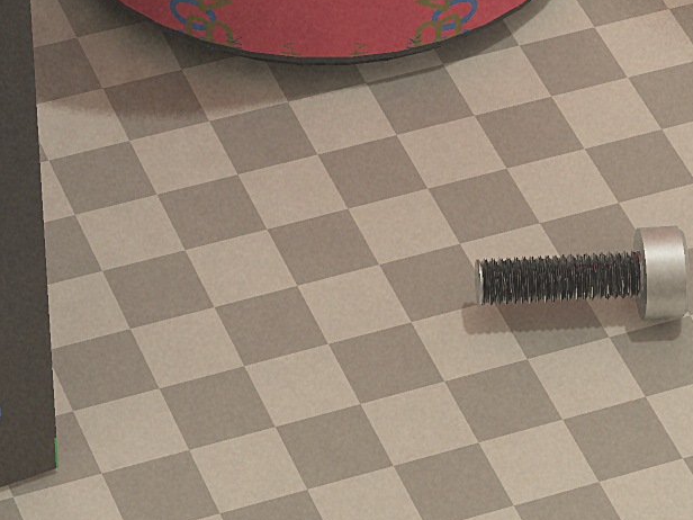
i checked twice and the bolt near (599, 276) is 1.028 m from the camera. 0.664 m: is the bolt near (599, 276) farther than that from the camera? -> yes
